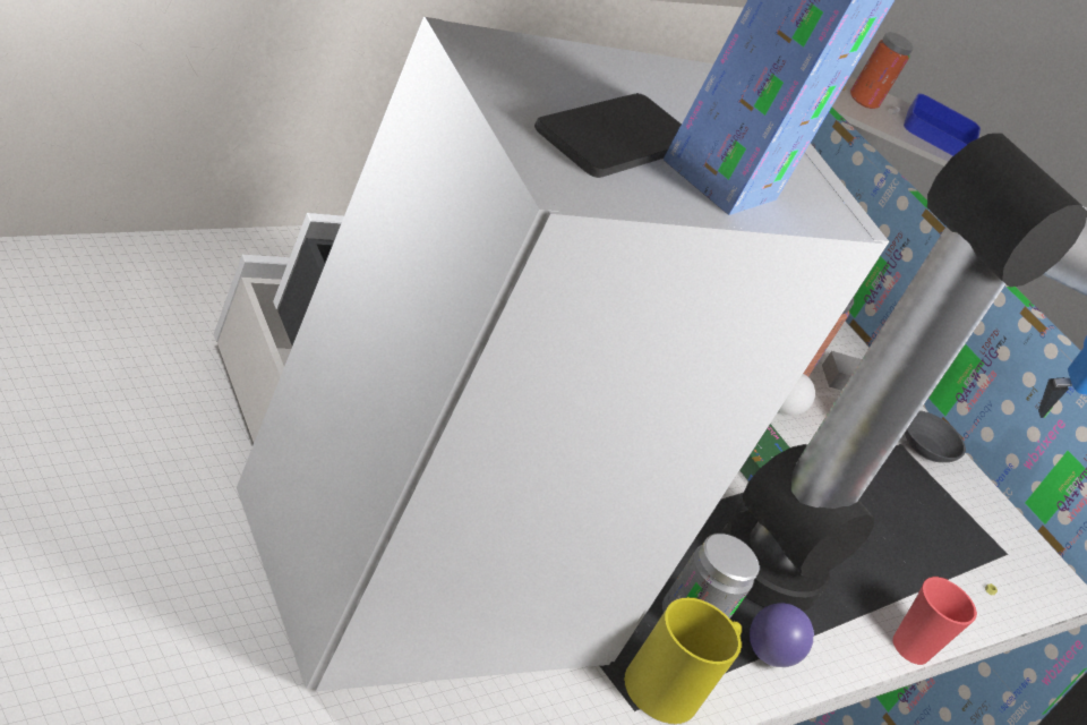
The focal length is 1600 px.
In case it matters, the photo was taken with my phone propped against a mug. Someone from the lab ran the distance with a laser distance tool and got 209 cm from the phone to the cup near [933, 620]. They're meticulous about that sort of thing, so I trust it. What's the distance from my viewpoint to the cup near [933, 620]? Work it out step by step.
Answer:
Depth: about 209.0 cm, as given
So the depth is 209.0 cm.
